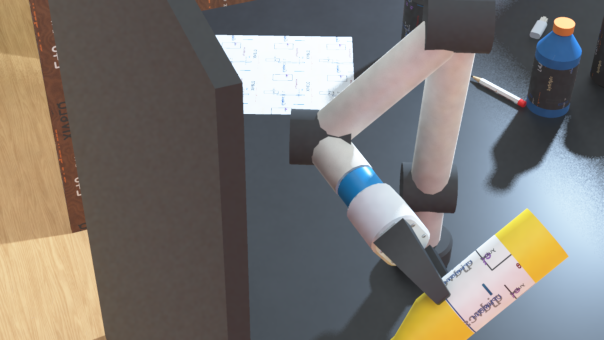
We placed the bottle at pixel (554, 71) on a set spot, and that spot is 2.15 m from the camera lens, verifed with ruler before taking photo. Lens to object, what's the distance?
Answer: That's given as 2.15 m.
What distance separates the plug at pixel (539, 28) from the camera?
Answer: The depth is 2.45 m.
